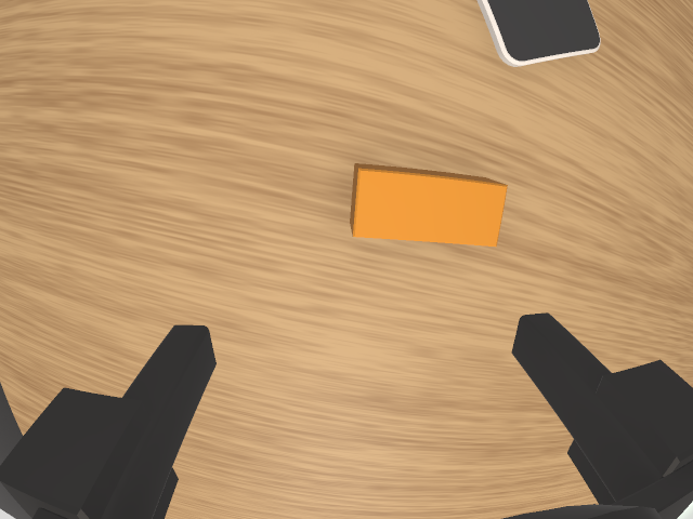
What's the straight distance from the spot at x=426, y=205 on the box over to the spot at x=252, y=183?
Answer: Looks like 81 millimeters.
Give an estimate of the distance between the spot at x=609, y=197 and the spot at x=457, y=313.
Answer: Estimated: 120 millimeters.
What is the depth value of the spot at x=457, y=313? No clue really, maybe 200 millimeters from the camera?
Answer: Close to 192 millimeters.
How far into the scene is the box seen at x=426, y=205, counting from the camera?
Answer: Maybe 143 millimeters.
